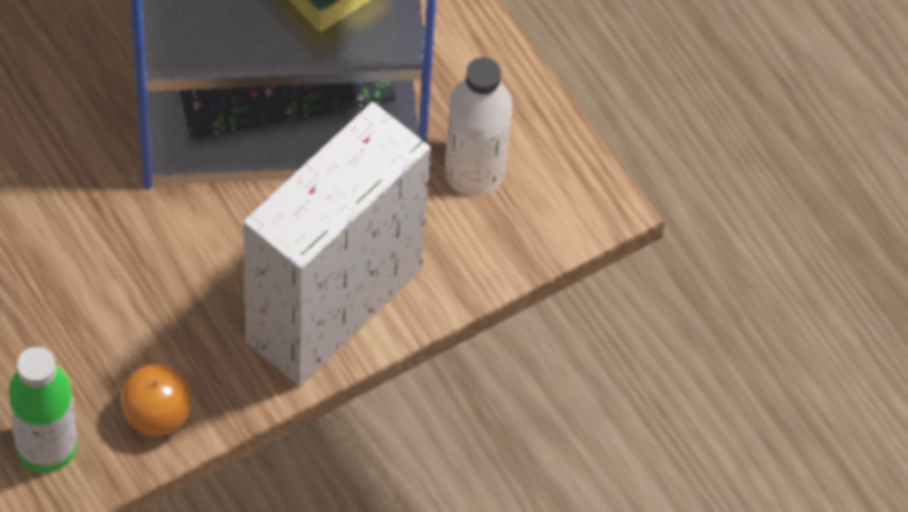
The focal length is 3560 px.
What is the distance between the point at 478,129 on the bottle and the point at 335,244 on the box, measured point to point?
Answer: Around 0.22 metres.
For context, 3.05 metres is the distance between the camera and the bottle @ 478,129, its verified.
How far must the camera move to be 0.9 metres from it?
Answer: 2.15 metres.
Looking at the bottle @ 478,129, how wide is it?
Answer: Around 0.05 metres.
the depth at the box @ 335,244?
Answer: Around 2.89 metres.
